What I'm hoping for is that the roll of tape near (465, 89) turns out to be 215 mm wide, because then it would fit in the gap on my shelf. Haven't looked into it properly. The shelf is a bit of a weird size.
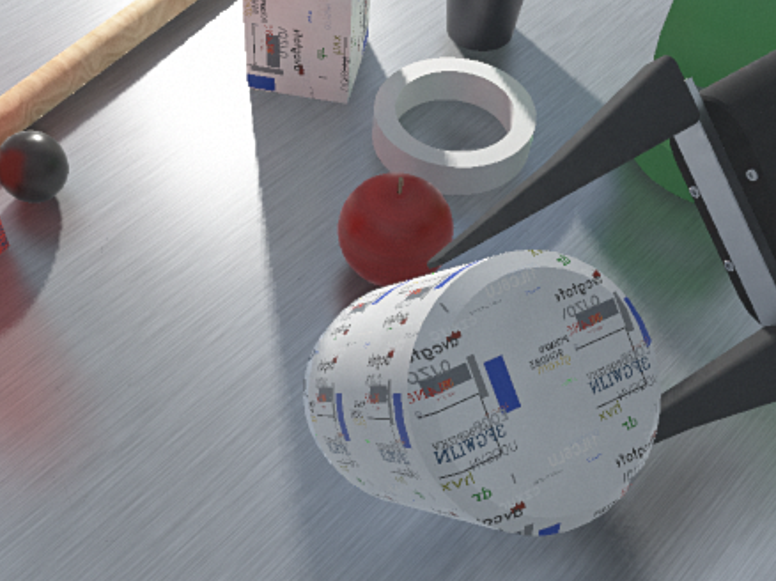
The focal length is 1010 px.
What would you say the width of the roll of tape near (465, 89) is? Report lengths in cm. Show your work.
Distance from the camera ≈ 63.1 cm
Edges: (372, 126), (534, 126)
Span in pixels = 534 - 372 = 162 px
Physical span = distance from the camera × span in pixels / focal length = 63.1 × 162 / 1010 = 10.1 cm
